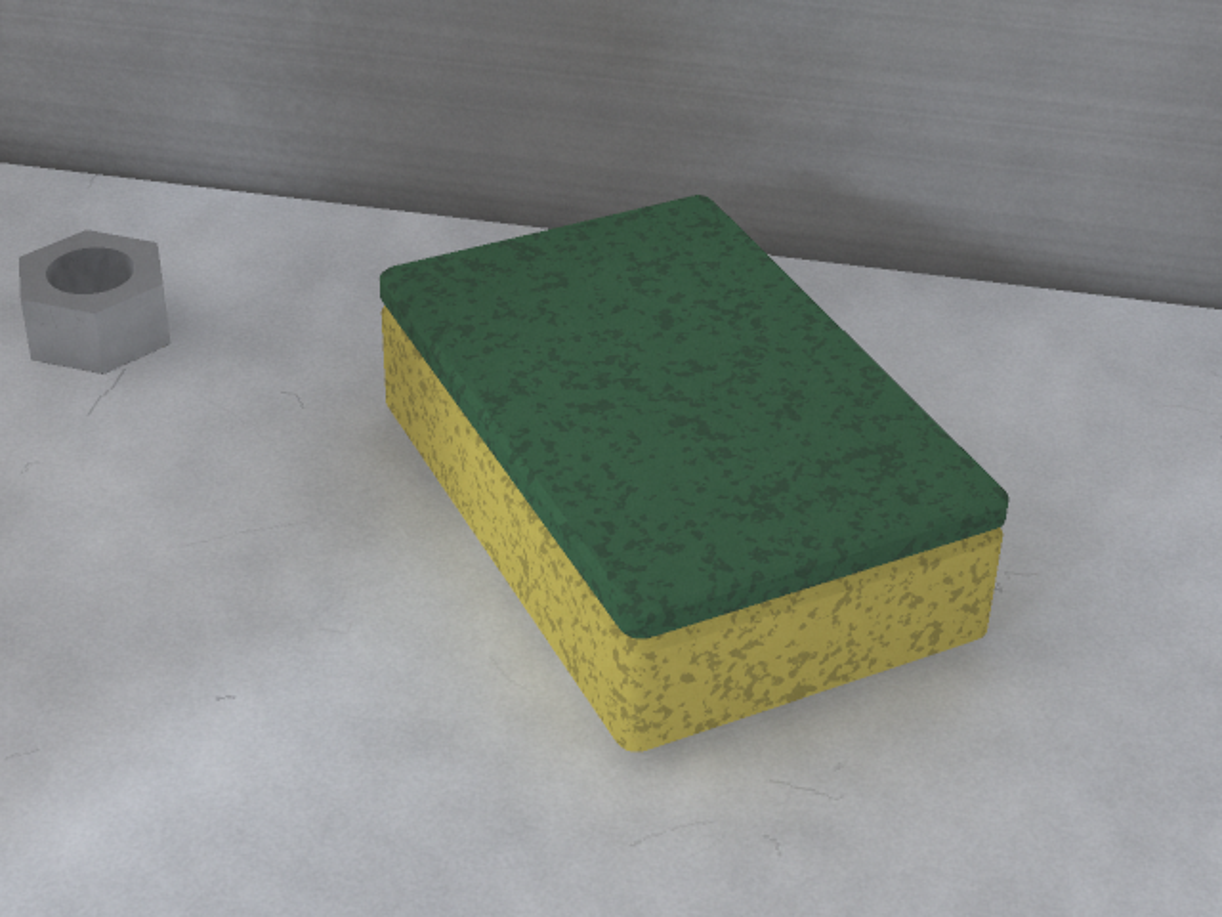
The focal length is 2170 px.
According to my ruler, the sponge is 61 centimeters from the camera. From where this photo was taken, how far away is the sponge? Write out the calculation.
Distance = 61.0 cm (as stated)
There's nothing to calculate: the depth is 61.0 cm.
